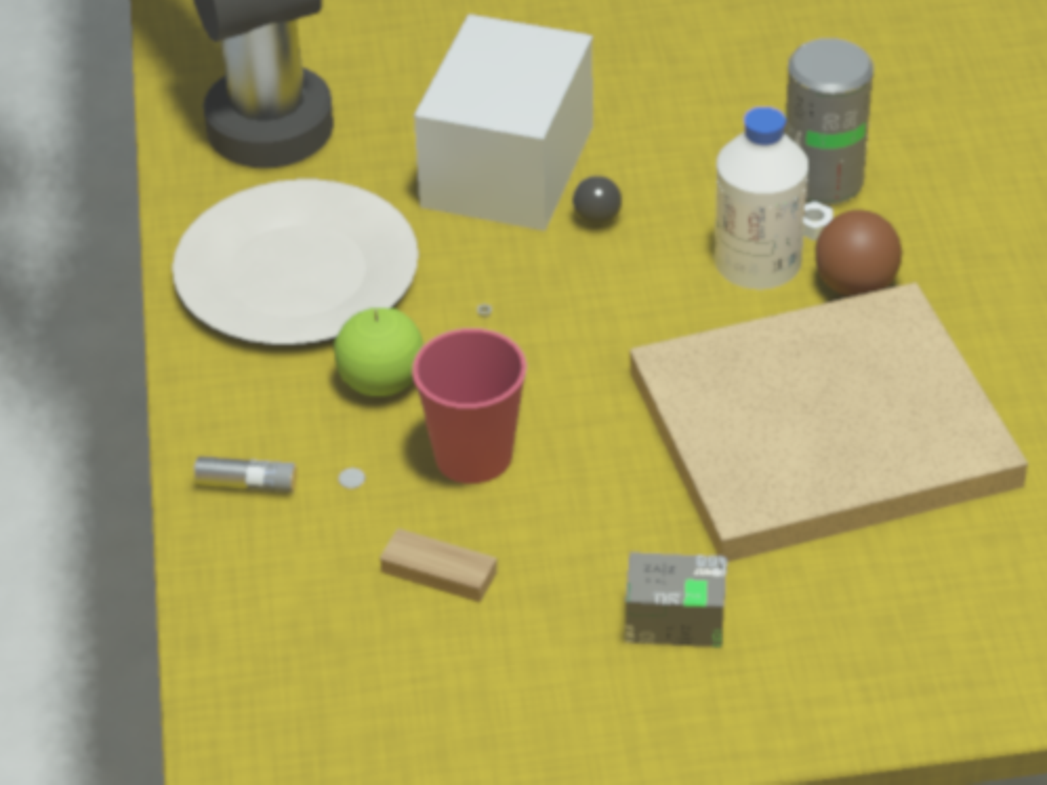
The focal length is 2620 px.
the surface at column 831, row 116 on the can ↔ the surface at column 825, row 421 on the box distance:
27 cm
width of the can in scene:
6 cm
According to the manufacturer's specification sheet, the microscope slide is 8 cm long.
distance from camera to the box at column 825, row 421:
187 cm
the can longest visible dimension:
13 cm
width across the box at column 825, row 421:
23 cm
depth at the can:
202 cm
